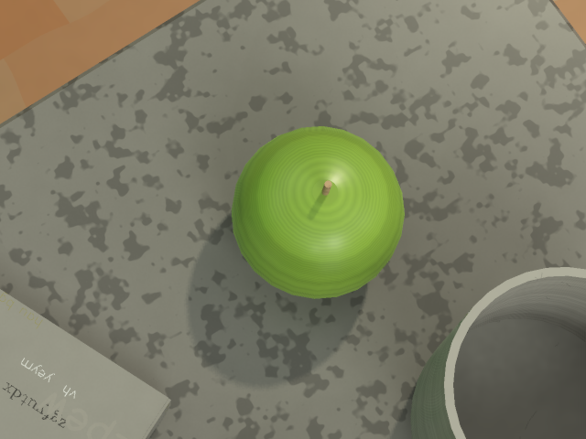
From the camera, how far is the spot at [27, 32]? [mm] 1340mm
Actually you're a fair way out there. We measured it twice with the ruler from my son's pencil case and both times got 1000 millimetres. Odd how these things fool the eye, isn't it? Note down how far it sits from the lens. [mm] 1000mm
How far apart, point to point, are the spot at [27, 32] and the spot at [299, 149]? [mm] 553mm
